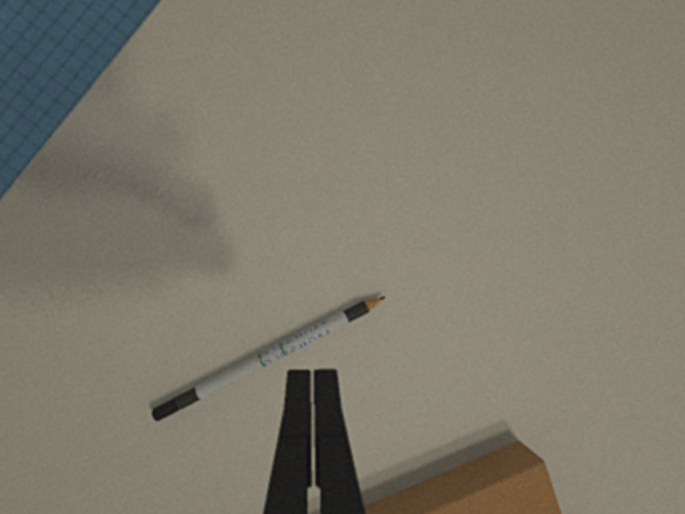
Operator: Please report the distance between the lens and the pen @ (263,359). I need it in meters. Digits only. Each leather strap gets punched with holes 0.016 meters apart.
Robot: 0.22
